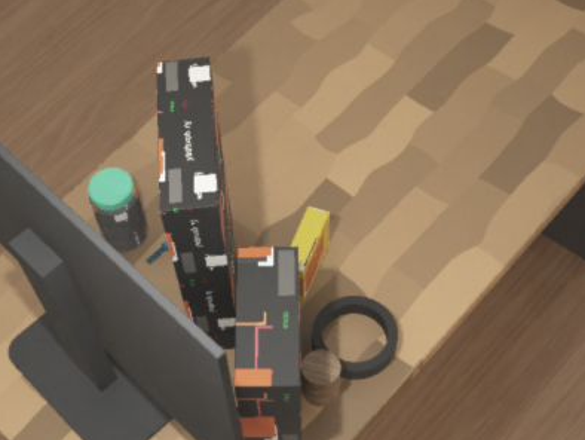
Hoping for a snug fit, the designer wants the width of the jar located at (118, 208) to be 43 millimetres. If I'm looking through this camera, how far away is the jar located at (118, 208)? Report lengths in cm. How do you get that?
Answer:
Actual span ≈ 5.8 cm
Edges: (95, 217), (140, 202)
Apparent span = sqrt((140 - 95)^2 + (217 - 202)^2) = 47 px
Focal length ≈ 910 px
Depth = focal length * actual span / apparent span = 910 * 5.8 / 47 = 112.3 cm
